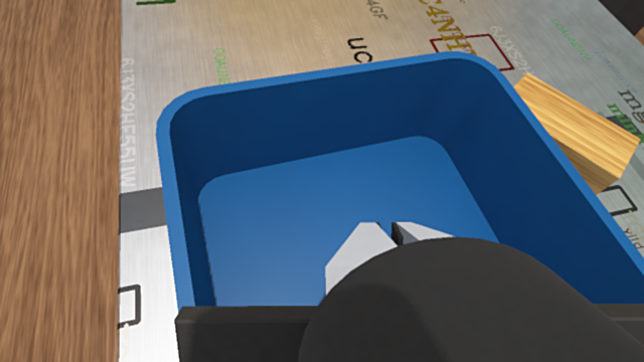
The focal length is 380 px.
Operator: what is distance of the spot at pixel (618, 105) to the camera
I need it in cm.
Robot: 35.2 centimetres.
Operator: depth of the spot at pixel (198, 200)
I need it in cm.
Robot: 25.5 centimetres.
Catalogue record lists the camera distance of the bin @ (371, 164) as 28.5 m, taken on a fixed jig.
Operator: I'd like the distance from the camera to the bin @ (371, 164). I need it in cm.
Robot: About 28.5 centimetres, going by the photo. Is 28.5 m a typo?
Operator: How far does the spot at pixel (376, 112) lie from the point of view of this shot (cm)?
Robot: 26 centimetres.
